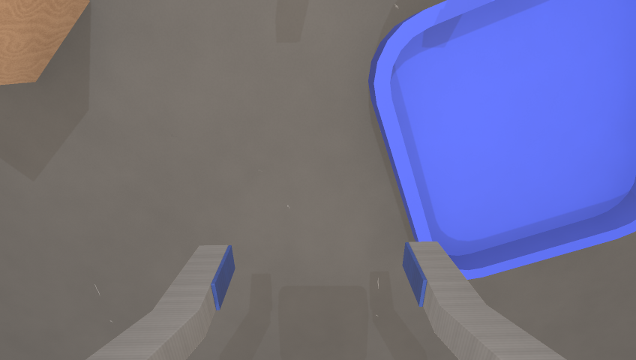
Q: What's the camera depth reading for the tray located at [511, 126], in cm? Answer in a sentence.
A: I'd say 16.1 cm.
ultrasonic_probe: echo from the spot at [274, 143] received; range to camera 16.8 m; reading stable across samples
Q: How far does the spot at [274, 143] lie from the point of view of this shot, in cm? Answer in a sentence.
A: About 16.8 cm, going by the photo. Is 16.8 m a typo?
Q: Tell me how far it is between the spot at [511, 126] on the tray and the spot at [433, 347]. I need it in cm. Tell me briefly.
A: Roughly 17.8 cm.
